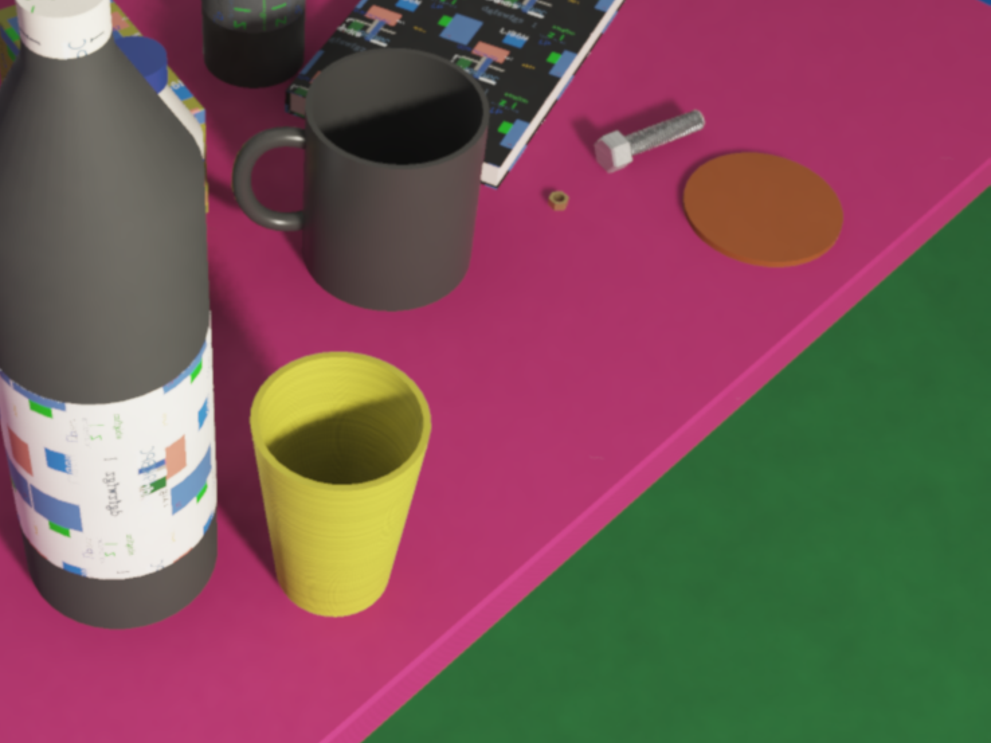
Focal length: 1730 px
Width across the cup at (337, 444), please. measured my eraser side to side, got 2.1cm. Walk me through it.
Depth ≈ 70.5 cm
Edge pixels: (257, 460), (408, 504)
Size in pixels = √((408 - 257)² + (504 - 460)²) = 157 px
Actual size = depth × size in pixels / focal length = 70.5 × 157 / 1730 = 6.4 cm
